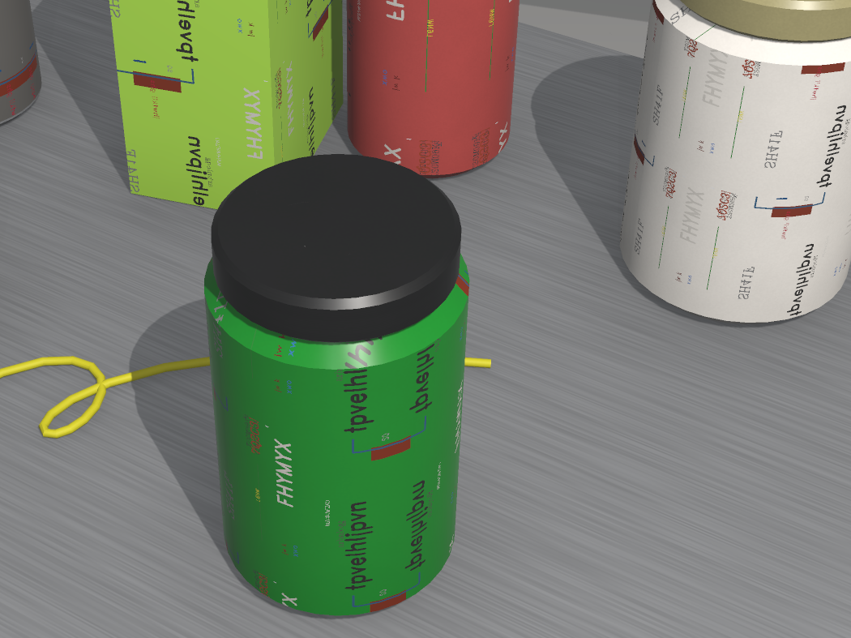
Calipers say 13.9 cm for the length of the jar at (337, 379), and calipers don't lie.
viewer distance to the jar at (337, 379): 42.9 cm.
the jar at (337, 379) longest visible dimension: 13.9 cm.
